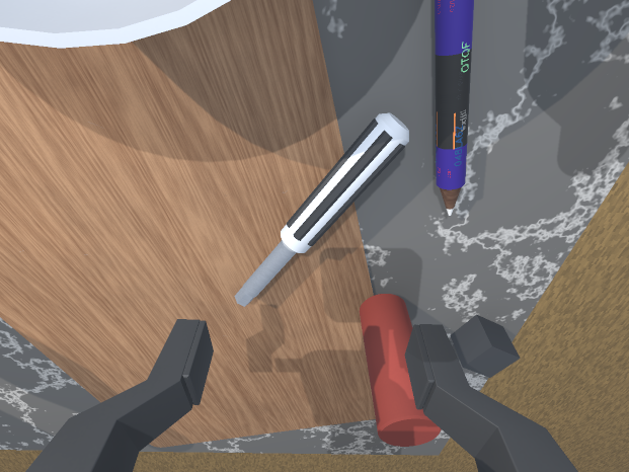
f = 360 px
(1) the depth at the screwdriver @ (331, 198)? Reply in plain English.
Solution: Measured from the camera, the screwdriver @ (331, 198) is 15.9cm away.
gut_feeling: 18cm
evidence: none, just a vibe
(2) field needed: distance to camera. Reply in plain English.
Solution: The screwdriver @ (331, 198) sits 15.9cm from the camera.
